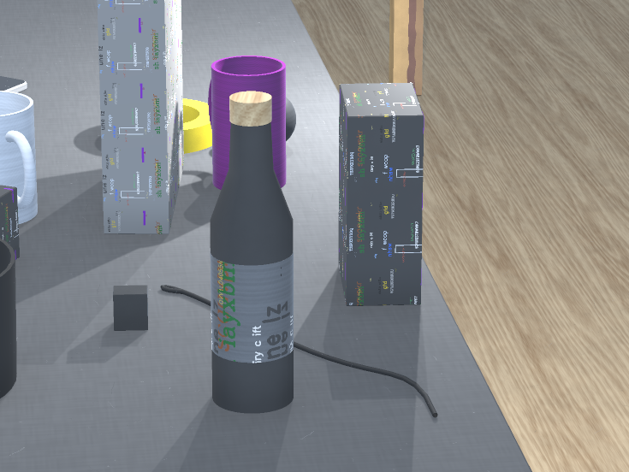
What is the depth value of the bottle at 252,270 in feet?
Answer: The bottle at 252,270 sits about 5.7 feet away.
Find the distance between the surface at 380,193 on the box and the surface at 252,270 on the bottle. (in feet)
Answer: My estimate is 0.8 feet.
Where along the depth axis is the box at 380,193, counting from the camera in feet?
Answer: Approximately 6.4 feet.
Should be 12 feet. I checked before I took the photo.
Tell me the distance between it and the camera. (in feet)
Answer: The stated value is 12 feet.
